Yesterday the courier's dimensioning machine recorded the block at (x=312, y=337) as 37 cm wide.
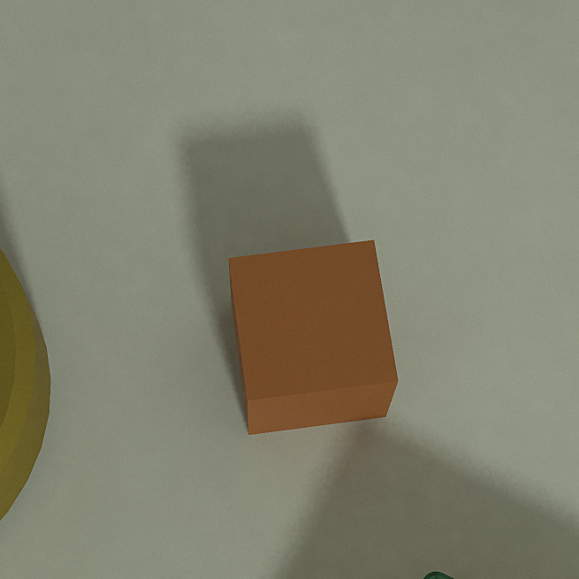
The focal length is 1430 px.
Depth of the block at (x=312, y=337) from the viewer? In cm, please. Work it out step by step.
37 cm can't be right, so I'll go by the picture.
Actual size: about 3.7 cm
Edges: (236, 346), (388, 326)
Size in pixels = sqrt((388 - 236)^2 + (346 - 326)^2) = 153 px
Distance from the camera = focal length * actual size / size in pixels = 1430 * 3.7 / 153 = 34.6 cm
